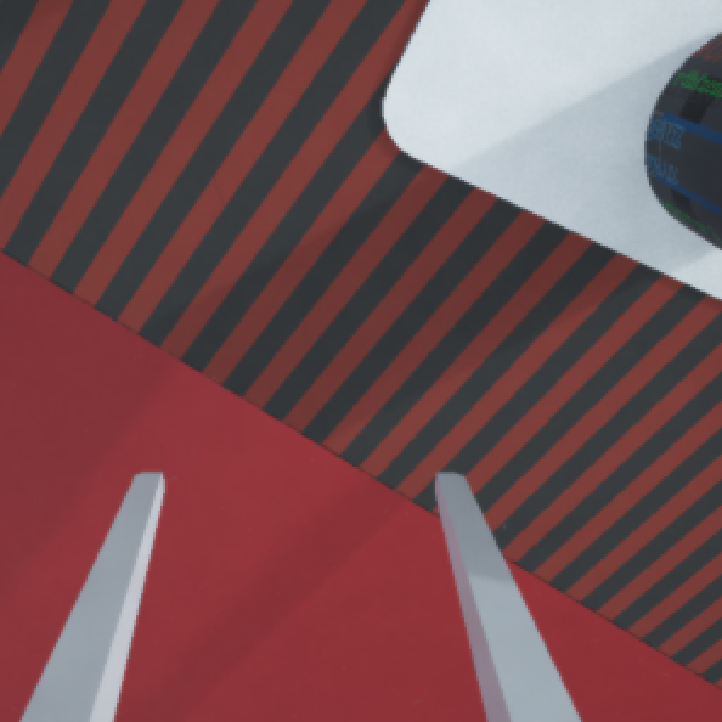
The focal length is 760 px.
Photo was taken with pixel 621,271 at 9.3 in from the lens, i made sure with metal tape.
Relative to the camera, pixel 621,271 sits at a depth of 9.3 in.
